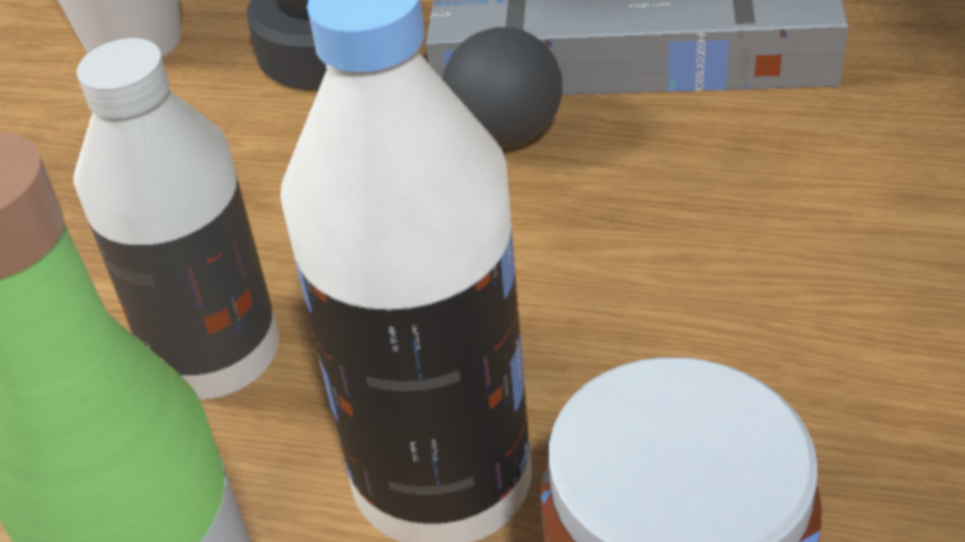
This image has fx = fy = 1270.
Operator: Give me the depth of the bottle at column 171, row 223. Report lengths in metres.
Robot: 0.459 metres.
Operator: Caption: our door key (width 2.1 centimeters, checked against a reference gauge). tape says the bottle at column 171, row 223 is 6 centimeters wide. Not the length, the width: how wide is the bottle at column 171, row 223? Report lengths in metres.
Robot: 0.06 metres.
